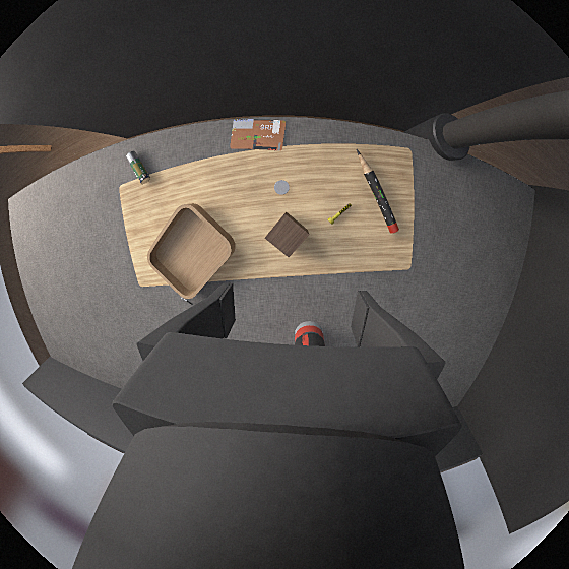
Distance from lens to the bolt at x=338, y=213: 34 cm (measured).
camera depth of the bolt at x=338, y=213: 34 cm
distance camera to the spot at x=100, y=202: 35 cm
